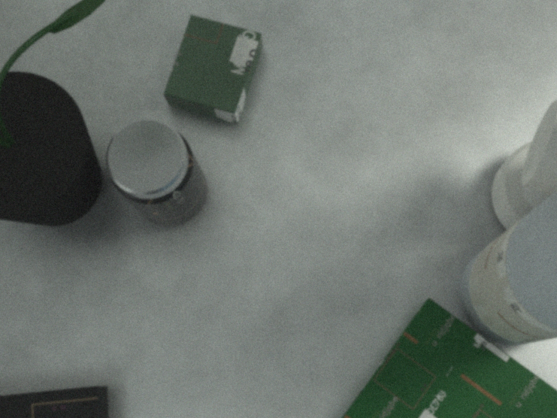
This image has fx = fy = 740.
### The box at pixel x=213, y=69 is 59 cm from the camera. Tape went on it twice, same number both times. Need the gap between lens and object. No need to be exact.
59 cm

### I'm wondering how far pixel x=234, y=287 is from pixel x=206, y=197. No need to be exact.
7 cm

